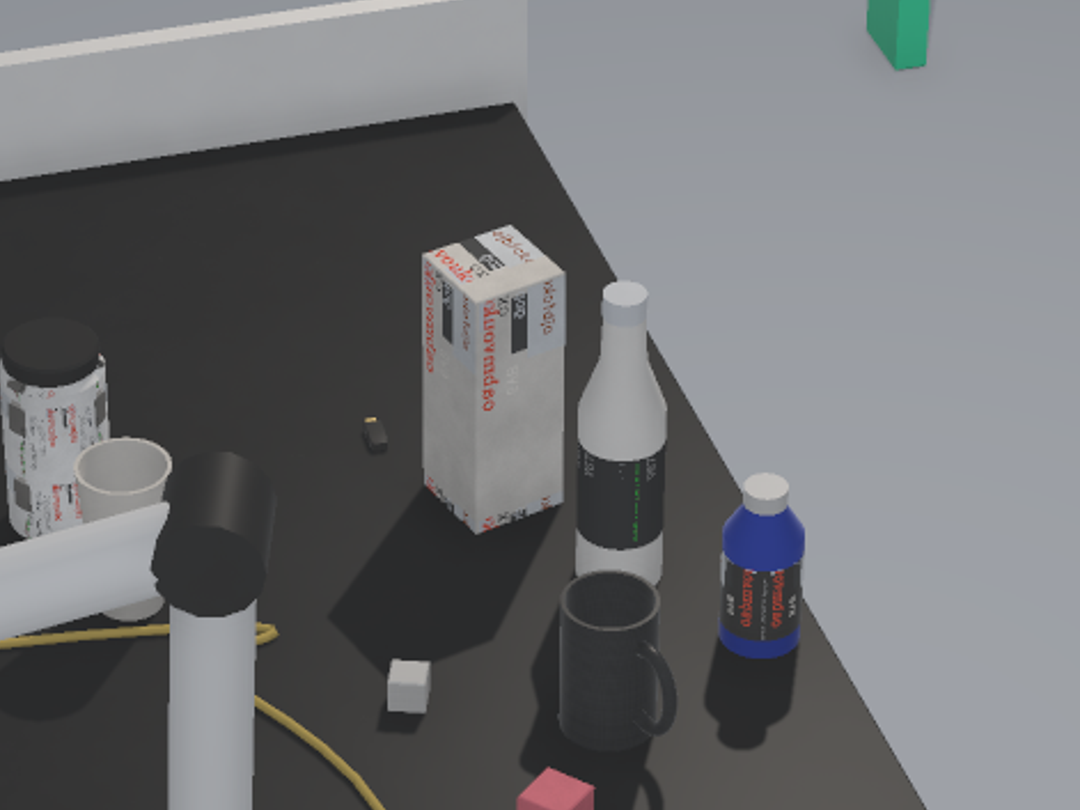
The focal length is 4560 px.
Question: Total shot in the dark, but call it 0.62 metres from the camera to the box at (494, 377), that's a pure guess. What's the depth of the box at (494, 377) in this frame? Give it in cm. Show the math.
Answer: Physical size ≈ 9.8 cm
Edge pixels: (423, 379), (562, 379)
Apparent size = 562 − 423 = 139 px
Distance from the camera = focal length × physical size / apparent size = 4560 × 9.8 / 139 = 321.5 cm
